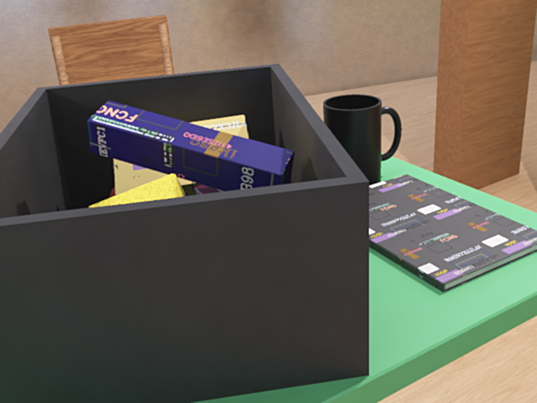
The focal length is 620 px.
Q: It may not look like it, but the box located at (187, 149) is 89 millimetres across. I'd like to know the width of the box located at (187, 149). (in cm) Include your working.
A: Actual size ≈ 8.9 cm, as given
Answer: 8.9 cm
